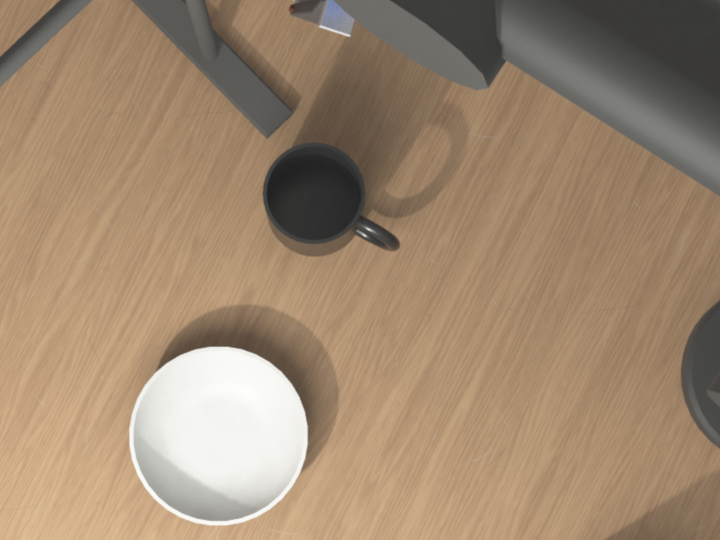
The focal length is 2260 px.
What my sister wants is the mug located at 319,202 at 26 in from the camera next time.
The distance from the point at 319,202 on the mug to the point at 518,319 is 7.2 in.
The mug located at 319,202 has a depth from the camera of 70.7 in.
